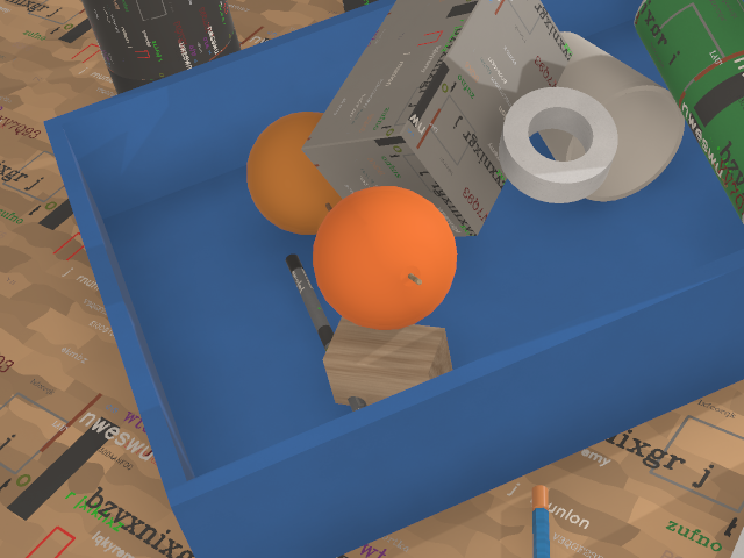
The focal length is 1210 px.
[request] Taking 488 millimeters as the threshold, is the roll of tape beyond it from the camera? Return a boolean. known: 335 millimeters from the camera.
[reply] false
